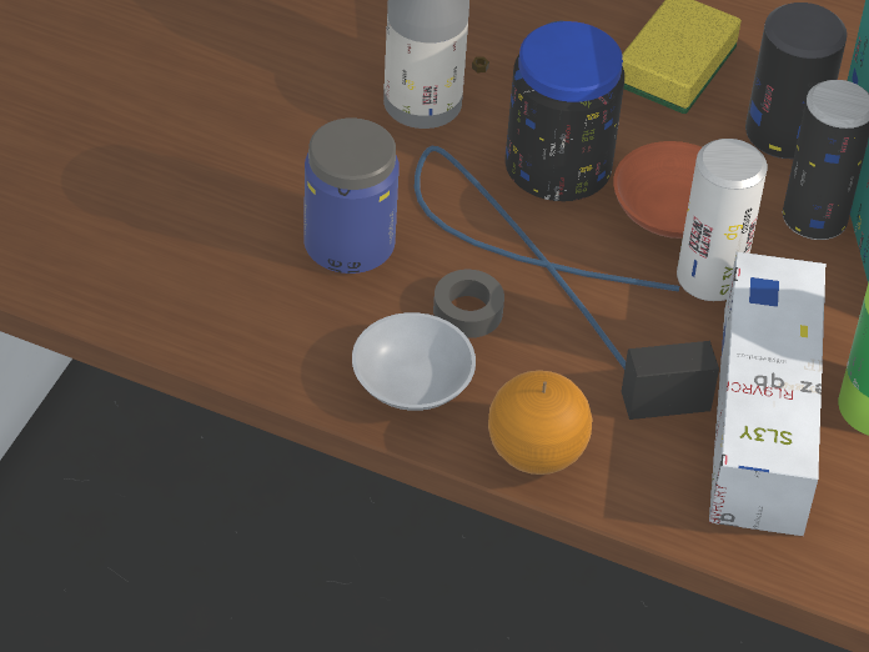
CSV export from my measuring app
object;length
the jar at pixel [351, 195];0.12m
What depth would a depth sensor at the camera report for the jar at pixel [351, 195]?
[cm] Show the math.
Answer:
Physical size = 12.0 cm (from the question)
Edge pixels: (349, 273), (353, 119)
Apparent size = sqrt((353 - 349)^2 + (273 - 119)^2) = 154 px
Focal length ≈ 2410 px
Distance = focal length * physical size / apparent size = 2410 * 12.0 / 154 = 187.8 cm
